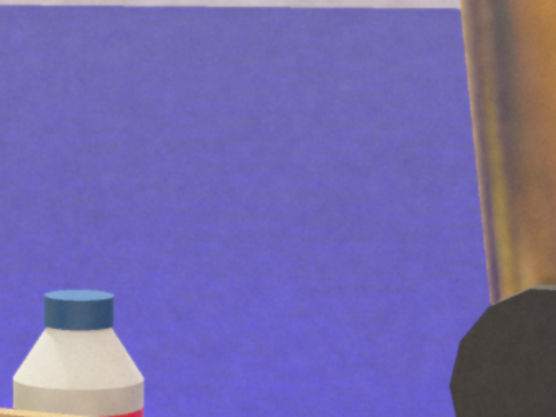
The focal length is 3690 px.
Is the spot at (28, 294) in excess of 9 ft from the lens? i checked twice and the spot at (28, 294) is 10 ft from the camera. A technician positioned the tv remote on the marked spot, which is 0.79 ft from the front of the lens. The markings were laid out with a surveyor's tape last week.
yes
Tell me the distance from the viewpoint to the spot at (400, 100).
approximately 16 ft
